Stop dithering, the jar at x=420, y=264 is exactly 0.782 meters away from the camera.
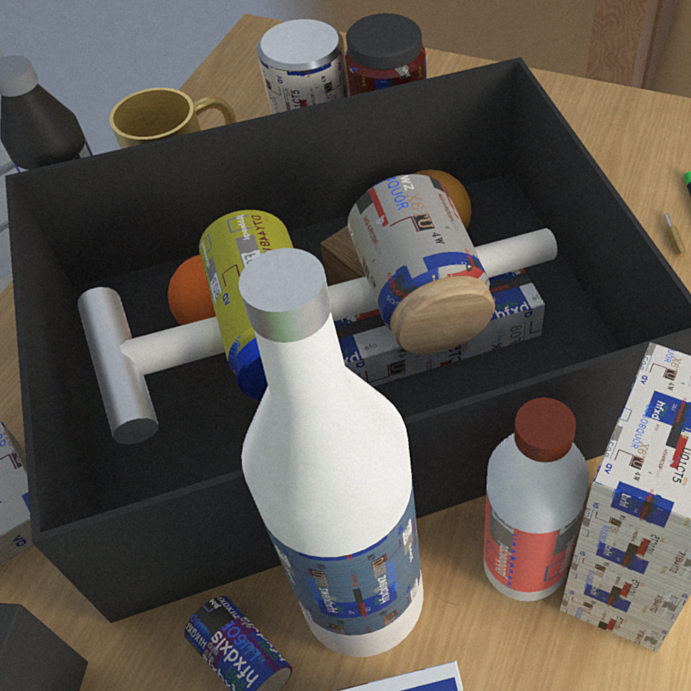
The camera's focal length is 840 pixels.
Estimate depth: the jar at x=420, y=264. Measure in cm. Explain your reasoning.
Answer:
Depth ≈ 78.2 cm (from the question)
So the depth is 78.2 cm.
